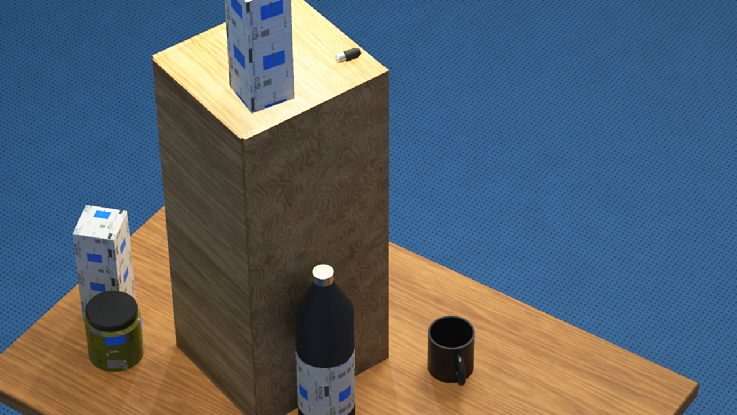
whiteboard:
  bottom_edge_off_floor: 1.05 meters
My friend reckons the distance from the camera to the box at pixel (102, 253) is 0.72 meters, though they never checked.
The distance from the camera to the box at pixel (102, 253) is 3.71 meters.
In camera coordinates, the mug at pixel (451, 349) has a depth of 3.67 meters.
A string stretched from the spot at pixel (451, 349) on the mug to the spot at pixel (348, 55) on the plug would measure 0.55 meters.
